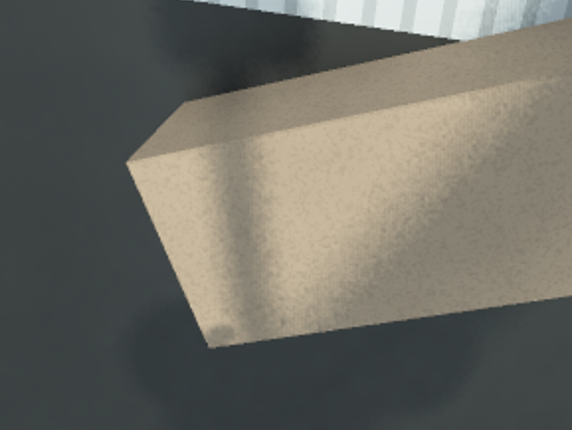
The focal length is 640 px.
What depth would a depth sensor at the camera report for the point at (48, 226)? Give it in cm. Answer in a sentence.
The camera sees the point at (48, 226) at a depth of 29.2 cm.
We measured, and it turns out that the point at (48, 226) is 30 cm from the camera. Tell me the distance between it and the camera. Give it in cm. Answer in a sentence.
The distance between the lens and the point at (48, 226) is 30 cm.
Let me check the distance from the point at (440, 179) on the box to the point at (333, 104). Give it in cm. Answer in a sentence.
The point at (440, 179) on the box and the point at (333, 104) are 4.1 cm apart.
